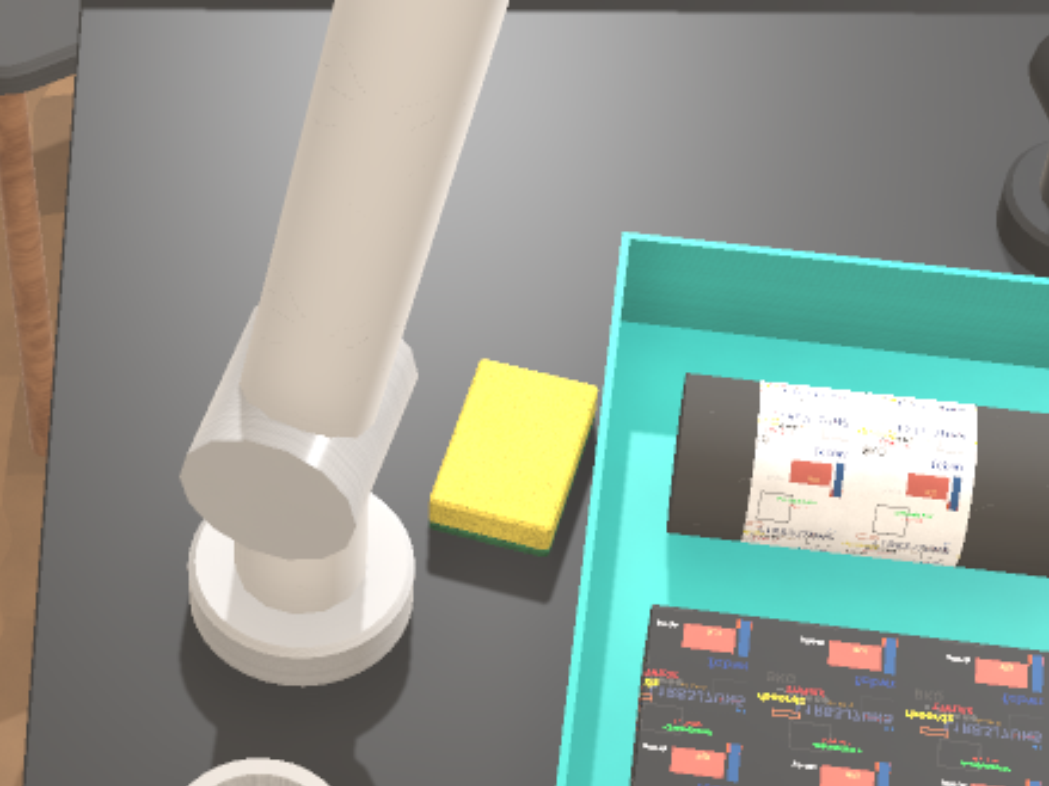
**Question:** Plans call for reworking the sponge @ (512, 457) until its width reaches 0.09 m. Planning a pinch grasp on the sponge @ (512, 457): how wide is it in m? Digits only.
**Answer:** 0.07

